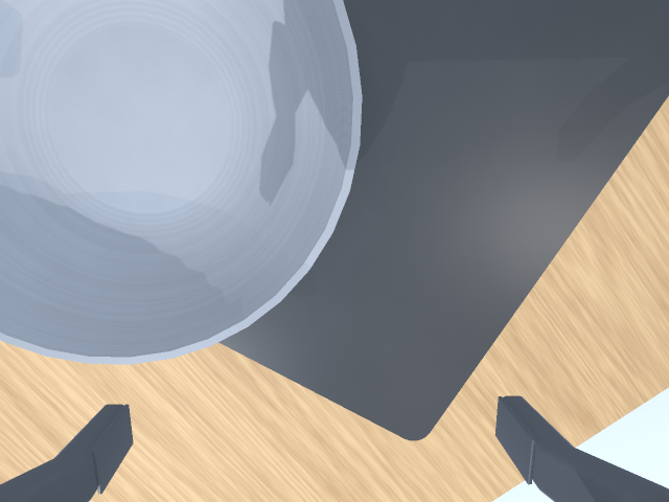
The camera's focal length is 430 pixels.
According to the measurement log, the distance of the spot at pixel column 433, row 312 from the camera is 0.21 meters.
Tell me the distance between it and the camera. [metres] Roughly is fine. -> 0.21 meters
